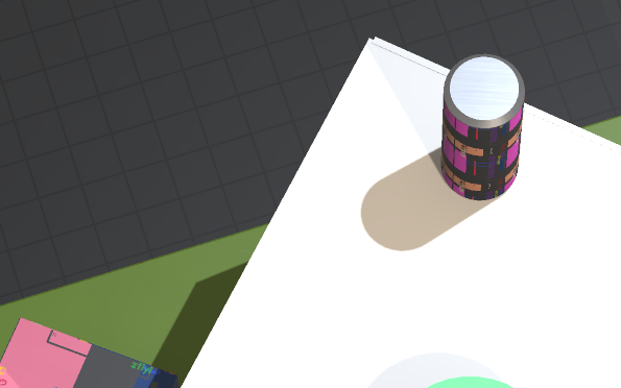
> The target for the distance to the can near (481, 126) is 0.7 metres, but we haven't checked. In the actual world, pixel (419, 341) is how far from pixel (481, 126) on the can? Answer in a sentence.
Taking depth into account, pixel (481, 126) on the can and pixel (419, 341) are 0.17 metres apart.
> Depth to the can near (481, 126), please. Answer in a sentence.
The z-distance from the camera to the can near (481, 126) is 2.21 metres.
